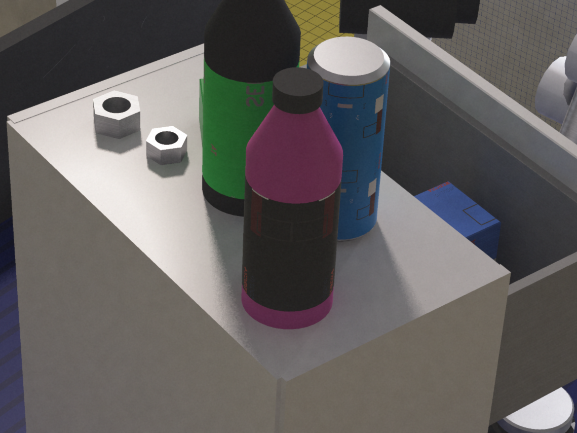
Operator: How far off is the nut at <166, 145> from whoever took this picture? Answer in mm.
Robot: Roughly 1336 mm from the viewpoint.
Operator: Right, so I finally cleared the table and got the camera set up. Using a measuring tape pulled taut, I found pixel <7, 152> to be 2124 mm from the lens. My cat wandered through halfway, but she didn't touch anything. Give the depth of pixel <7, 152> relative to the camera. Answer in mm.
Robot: 2124 mm, going by the figure you gave.
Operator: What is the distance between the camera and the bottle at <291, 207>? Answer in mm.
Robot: That's 1193 mm.
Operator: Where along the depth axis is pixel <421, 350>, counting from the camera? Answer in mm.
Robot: It's 1294 mm away.
